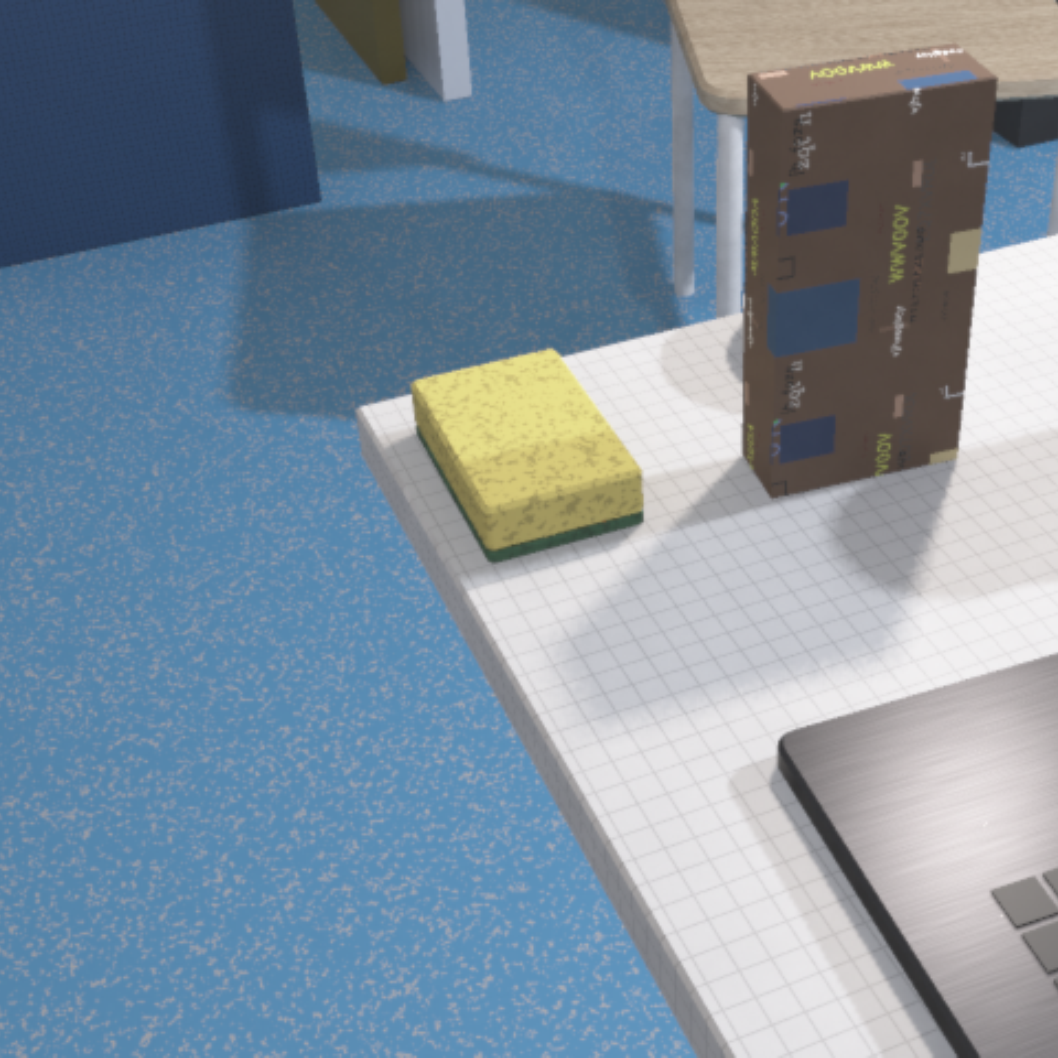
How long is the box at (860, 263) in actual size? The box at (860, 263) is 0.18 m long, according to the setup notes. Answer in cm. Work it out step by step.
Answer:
Actual span ≈ 18.0 cm (your figure)
There's nothing to calculate: the length is 18.0 cm.
